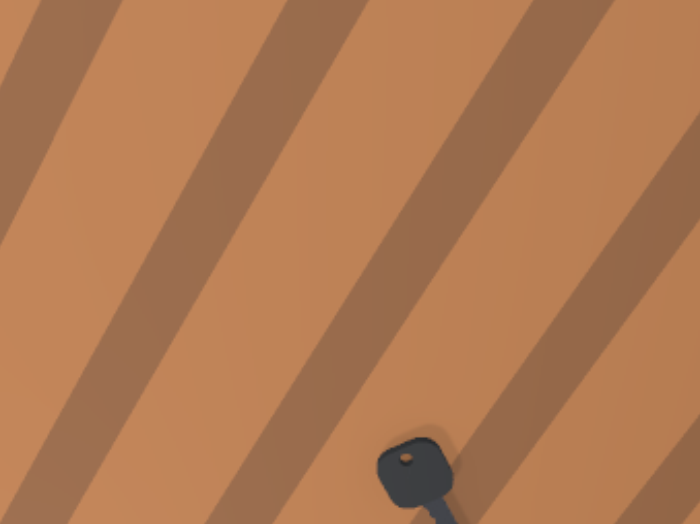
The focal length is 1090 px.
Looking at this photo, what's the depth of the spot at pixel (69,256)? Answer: 288 mm
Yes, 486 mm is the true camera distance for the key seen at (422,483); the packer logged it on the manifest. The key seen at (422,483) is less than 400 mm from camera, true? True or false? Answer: false
